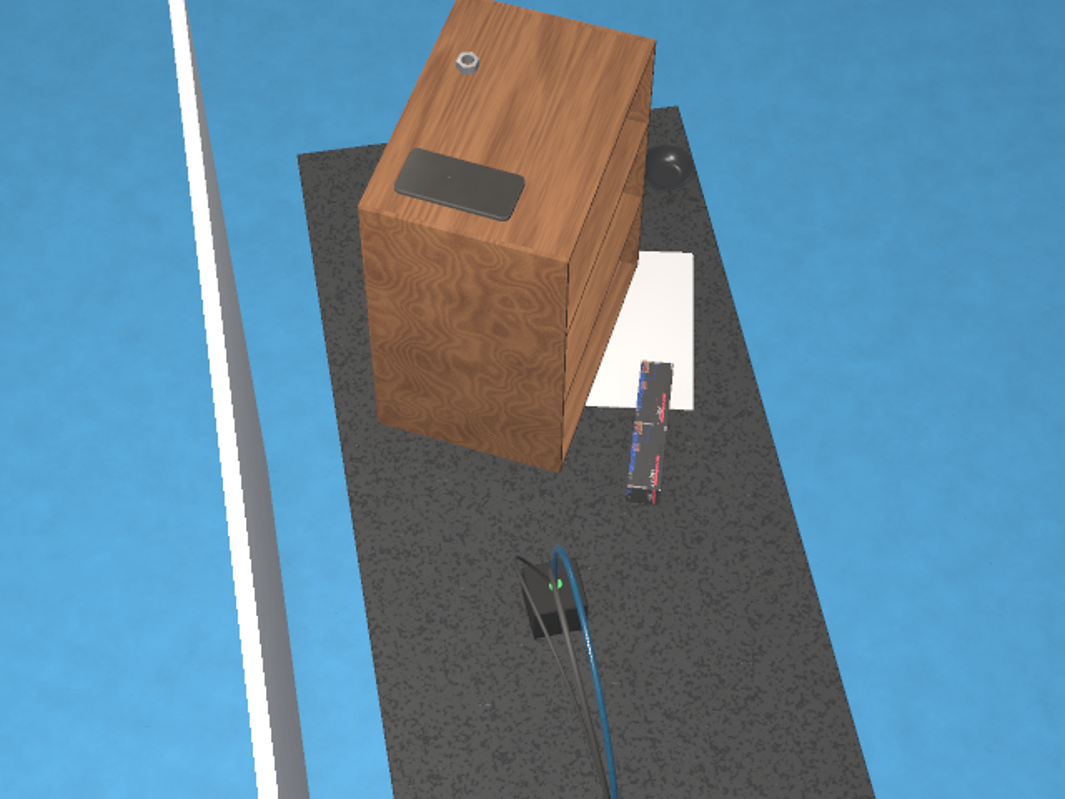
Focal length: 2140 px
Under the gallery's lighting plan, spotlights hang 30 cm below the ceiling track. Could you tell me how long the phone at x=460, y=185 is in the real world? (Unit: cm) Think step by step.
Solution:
Distance: about 260.1 cm
Endpoints: (402, 169), (517, 200)
Span in pixels = sqrt((517 - 402)^2 + (200 - 169)^2) = 119 px
Physical span = distance * span in pixels / focal length = 260.1 * 119 / 2140 = 14.5 cm
